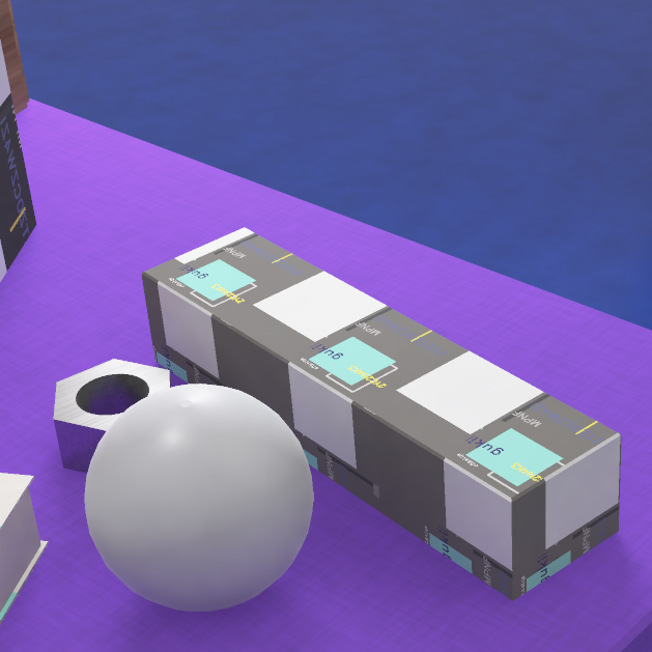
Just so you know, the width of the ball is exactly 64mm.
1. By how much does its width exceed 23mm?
41mm
